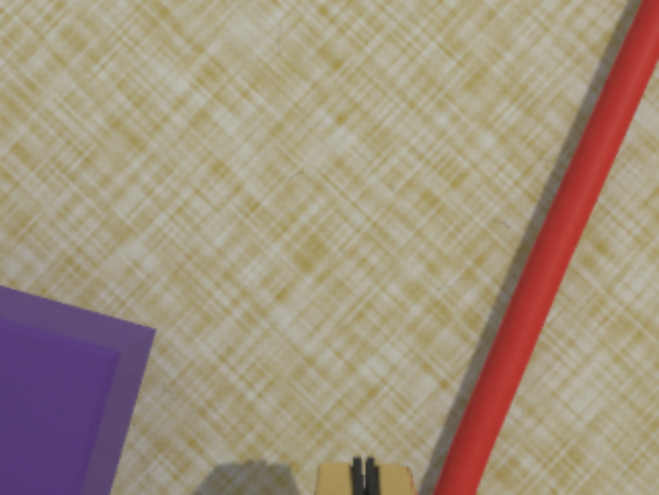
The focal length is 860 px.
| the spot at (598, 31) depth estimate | 15.2 cm |
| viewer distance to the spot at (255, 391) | 15 cm |
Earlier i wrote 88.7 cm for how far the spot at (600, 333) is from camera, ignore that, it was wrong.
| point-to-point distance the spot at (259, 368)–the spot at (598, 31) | 8.4 cm |
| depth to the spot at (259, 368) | 15 cm |
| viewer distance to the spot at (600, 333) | 15.2 cm |
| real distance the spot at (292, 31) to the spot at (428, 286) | 5.1 cm |
